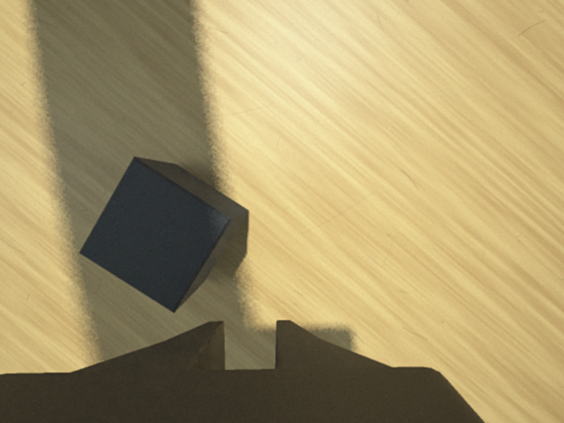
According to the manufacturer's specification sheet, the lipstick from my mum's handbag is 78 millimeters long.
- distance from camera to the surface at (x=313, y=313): 163 millimeters
